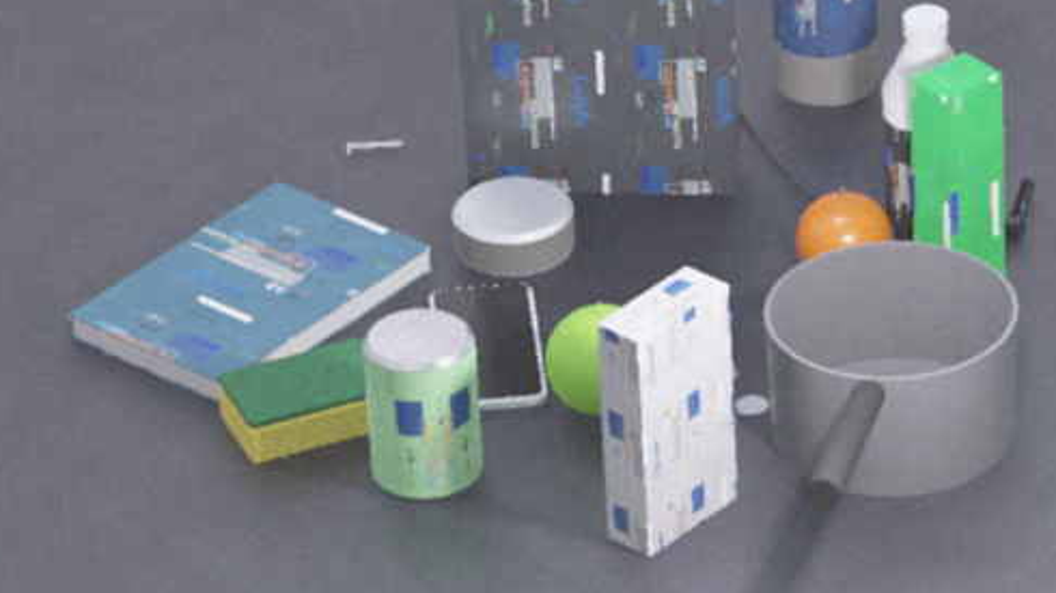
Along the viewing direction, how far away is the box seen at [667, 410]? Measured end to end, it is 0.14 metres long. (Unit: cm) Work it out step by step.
Real size: about 14.0 cm, as given
Opposite edges: (660, 282), (675, 538)
Size in the image = sqrt((675 - 660)^2 + (538 - 282)^2) = 256 px
Focal length: about 6780 px
Depth = focal length * real size / size in the image = 6780 * 14.0 / 256 = 370.8 cm
